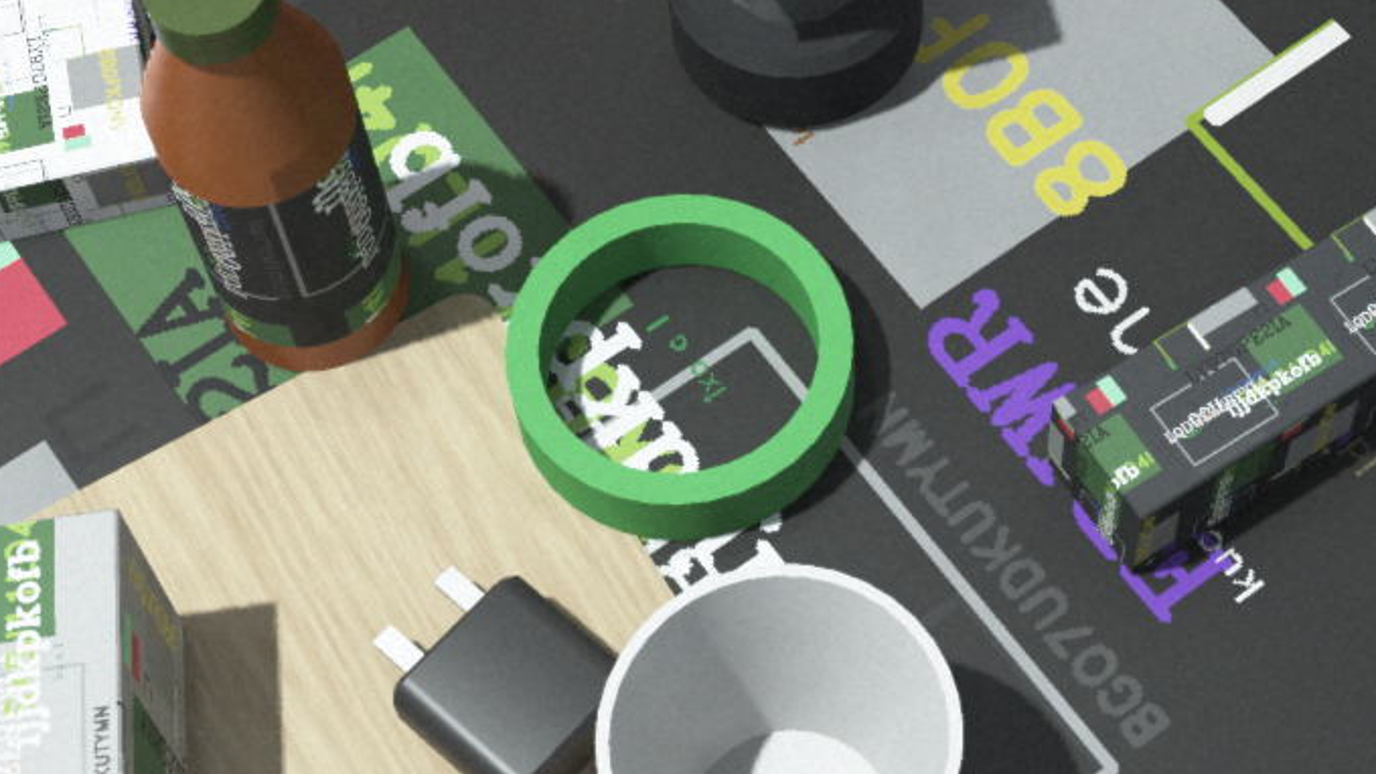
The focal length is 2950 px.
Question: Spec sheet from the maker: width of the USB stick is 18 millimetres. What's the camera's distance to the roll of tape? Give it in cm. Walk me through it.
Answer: Real span ~ 9.2 cm
Endpoints: (516, 408), (850, 325)
Apparent span = sqrt((850 - 516)**2 + (408 - 325)**2) = 344 px
Distance = focal length * real span / apparent span = 2950 * 9.2 / 344 = 78.9 cm
